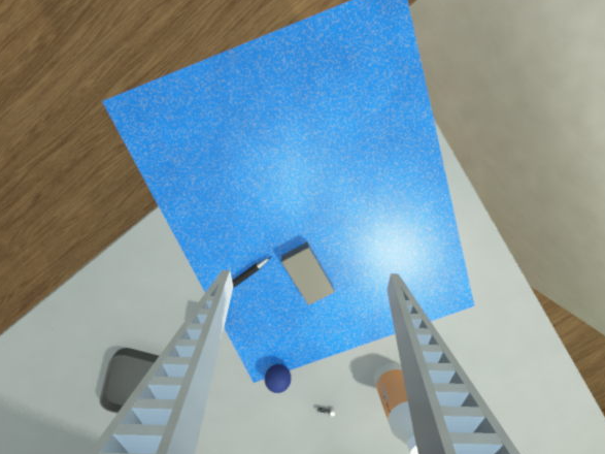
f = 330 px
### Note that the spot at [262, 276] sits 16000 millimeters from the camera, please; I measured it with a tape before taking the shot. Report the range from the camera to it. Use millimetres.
I think there's been a mix-up: it looks like 452 millimeters, not 16000 millimeters.

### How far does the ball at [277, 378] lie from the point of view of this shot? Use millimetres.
about 463 millimeters

